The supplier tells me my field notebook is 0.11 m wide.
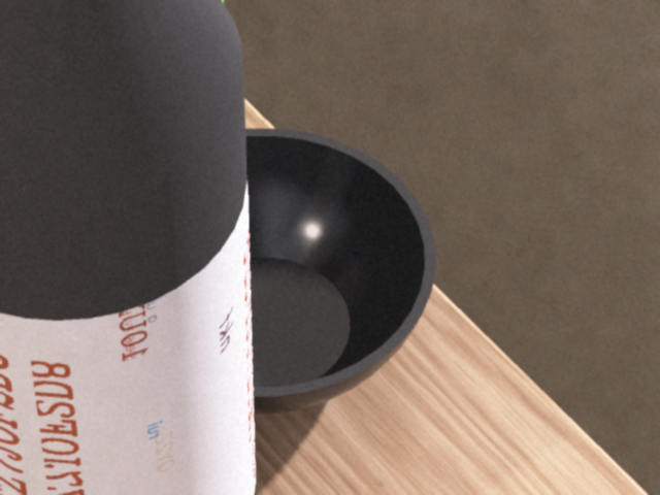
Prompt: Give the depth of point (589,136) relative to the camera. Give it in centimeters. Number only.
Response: 123.8

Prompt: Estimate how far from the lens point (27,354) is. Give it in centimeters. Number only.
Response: 55

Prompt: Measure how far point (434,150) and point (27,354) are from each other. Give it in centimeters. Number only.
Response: 83.6

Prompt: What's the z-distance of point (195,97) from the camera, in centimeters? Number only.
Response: 51.9

